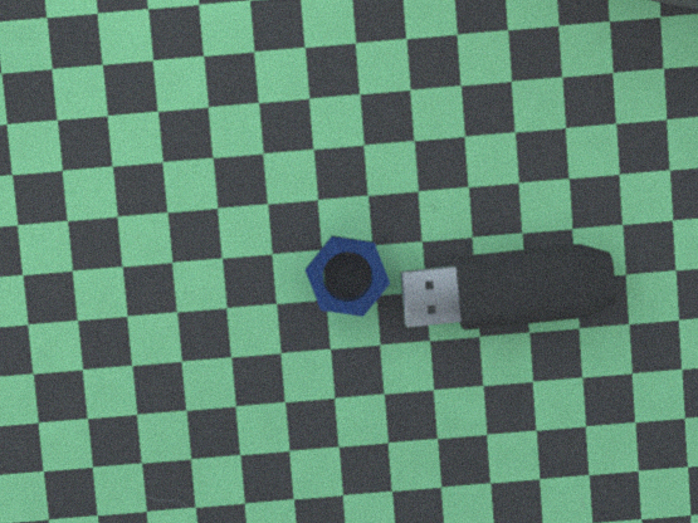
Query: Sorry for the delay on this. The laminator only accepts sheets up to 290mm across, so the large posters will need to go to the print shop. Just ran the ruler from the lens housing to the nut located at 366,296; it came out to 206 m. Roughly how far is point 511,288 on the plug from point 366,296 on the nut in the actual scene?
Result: approx 31mm
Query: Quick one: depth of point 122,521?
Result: 217mm.
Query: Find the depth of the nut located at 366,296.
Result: 206 m can't be right. It looks like about 206mm.
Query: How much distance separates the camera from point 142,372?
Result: About 215mm from the camera.
